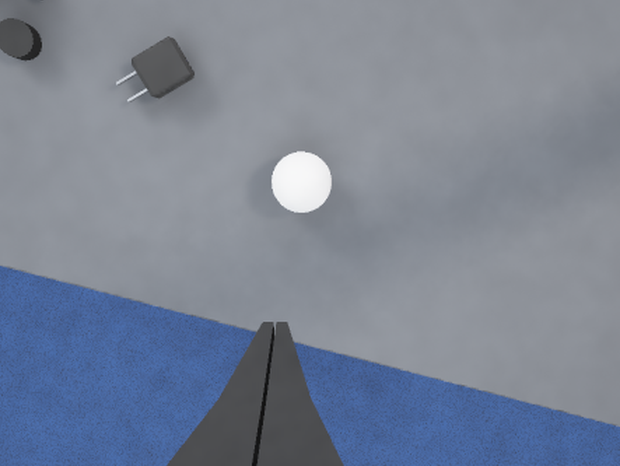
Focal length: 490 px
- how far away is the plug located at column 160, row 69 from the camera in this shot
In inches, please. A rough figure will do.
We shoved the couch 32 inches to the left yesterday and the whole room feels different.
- 13 inches
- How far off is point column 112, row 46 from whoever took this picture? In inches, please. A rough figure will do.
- 13 inches
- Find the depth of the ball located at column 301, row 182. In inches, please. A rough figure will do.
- 13 inches
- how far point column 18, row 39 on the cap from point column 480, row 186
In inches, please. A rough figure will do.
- 13 inches
